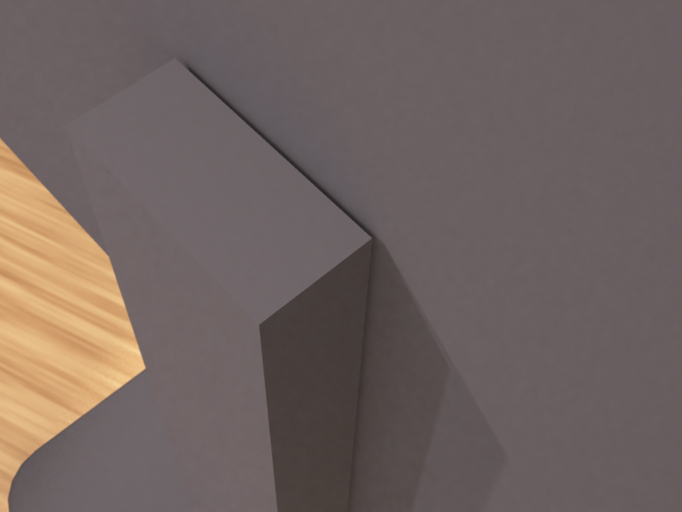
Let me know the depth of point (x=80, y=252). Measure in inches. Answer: Roughly 19 inches
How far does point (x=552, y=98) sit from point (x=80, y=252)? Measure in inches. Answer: Roughly 16 inches
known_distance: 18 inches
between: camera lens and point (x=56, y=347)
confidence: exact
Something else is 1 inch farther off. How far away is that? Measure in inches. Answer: 19 inches
